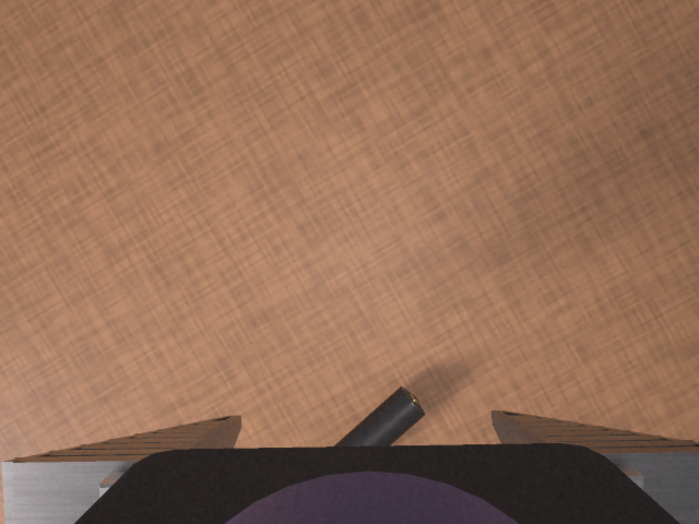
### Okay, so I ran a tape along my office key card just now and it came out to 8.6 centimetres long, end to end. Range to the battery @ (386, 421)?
approx. 18.5 centimetres

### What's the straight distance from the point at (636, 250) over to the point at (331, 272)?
approx. 12.1 centimetres

